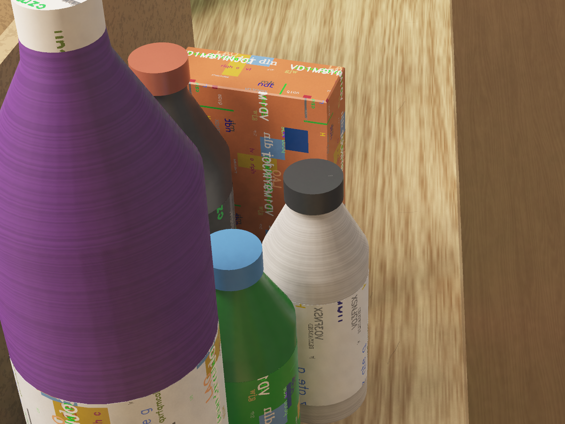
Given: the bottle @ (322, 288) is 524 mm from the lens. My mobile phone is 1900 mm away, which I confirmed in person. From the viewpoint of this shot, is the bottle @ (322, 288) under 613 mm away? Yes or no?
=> yes
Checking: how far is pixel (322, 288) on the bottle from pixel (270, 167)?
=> ~81 mm
